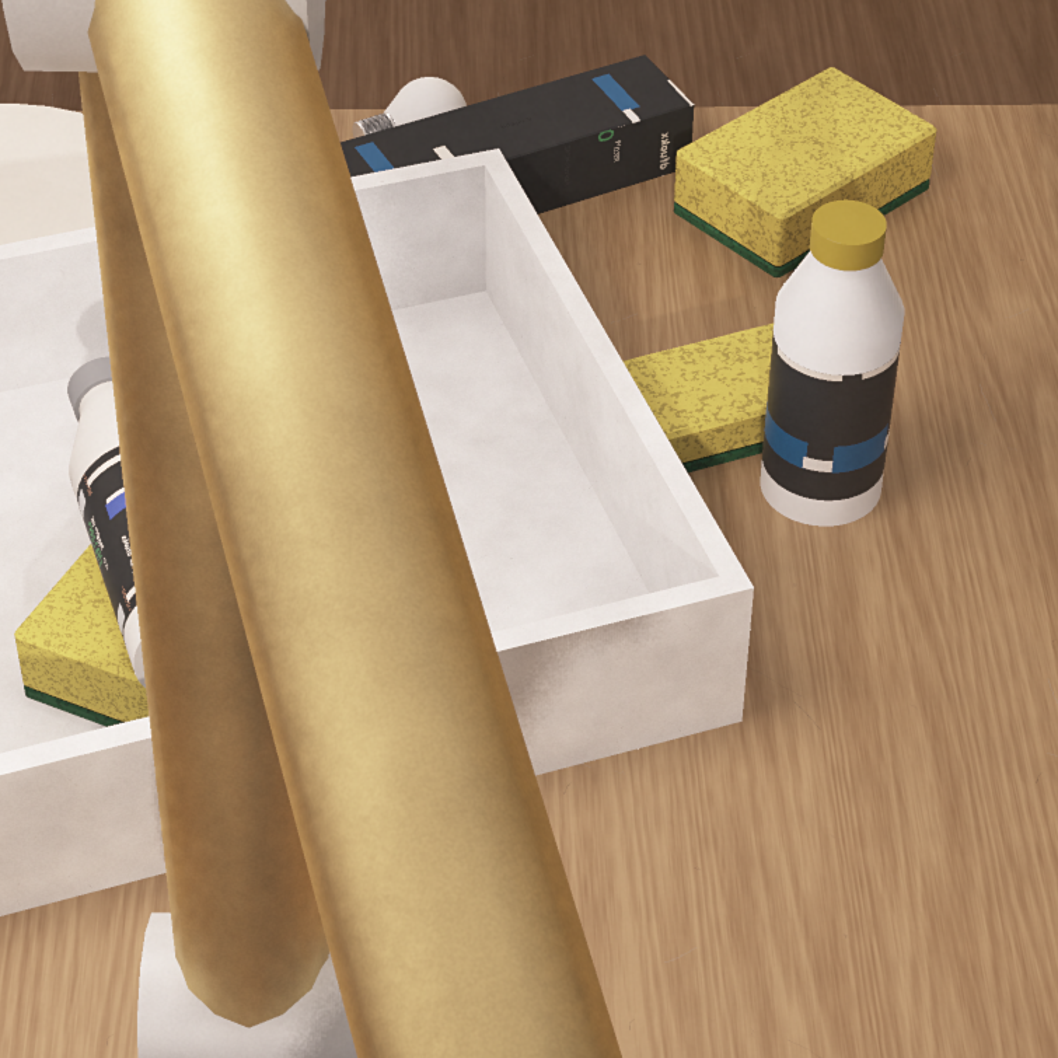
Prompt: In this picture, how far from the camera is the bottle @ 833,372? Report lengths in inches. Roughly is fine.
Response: It's 43 inches away.

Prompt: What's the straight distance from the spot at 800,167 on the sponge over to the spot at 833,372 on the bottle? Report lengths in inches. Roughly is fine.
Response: I'd say 8 inches.

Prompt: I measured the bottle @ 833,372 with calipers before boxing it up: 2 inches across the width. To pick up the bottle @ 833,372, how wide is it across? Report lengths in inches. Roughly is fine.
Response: 2 inches wide.

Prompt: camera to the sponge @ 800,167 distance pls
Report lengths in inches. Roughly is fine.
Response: That's 50 inches.

